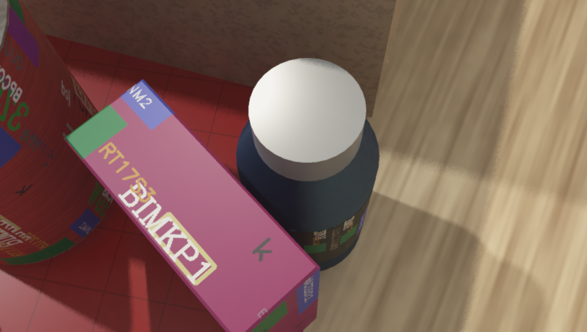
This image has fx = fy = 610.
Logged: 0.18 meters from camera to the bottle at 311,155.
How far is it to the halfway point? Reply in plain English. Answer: That comes to 0.09 meters.
